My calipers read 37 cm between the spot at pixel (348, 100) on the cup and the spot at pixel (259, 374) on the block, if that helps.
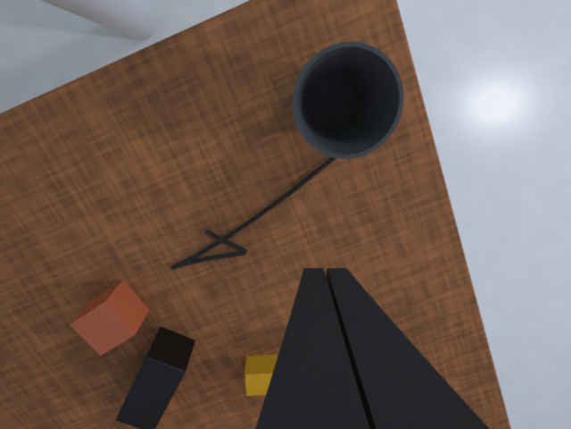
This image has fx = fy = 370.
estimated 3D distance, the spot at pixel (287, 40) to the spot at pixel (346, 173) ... 16.6 cm
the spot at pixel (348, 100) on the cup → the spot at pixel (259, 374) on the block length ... 37 cm
